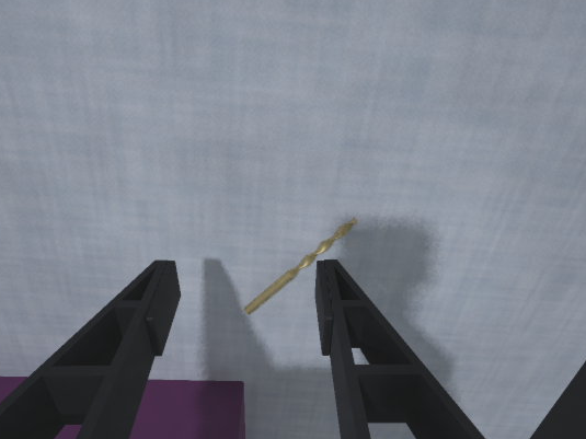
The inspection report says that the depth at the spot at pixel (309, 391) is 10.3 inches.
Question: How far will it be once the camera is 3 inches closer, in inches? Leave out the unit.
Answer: 7.3

